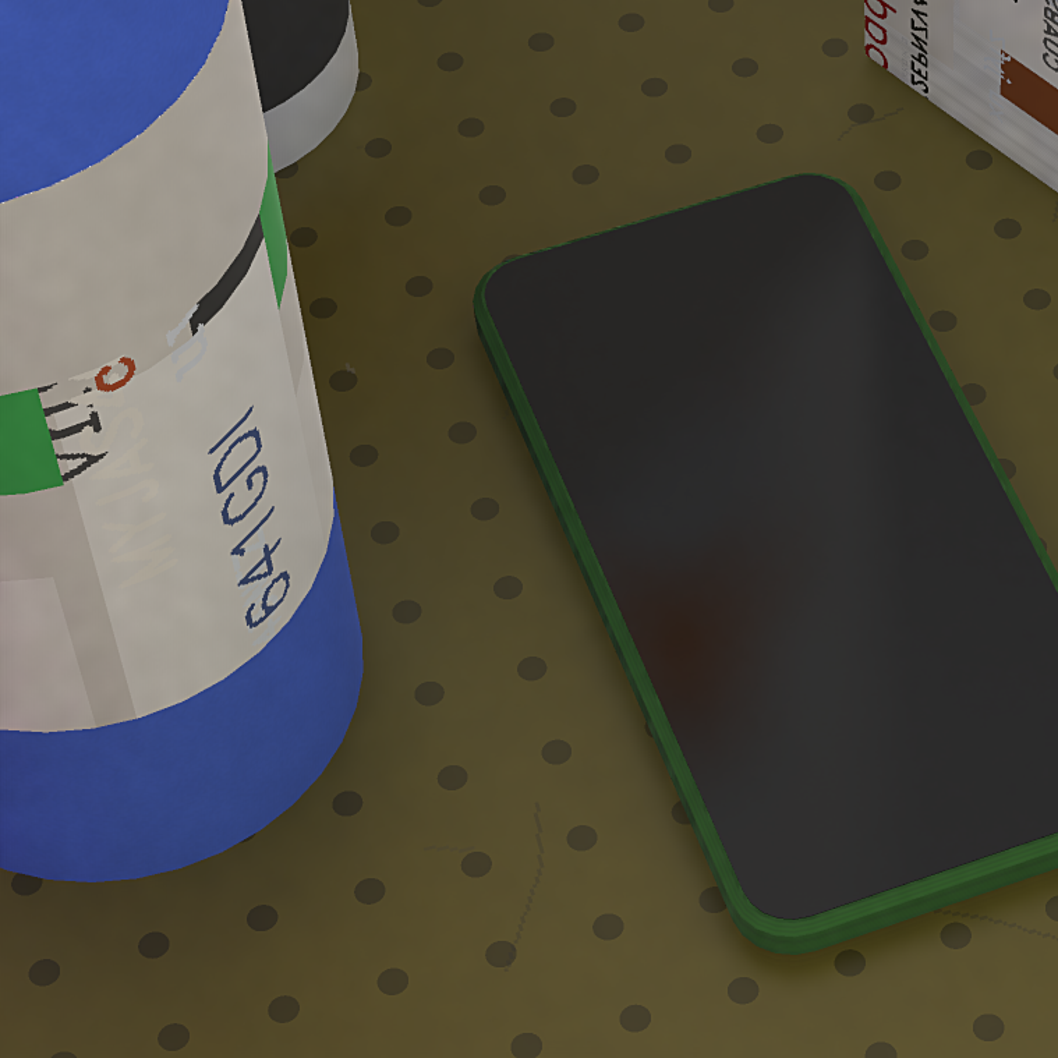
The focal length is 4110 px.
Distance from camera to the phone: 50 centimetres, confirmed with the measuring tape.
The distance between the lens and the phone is 50 centimetres.
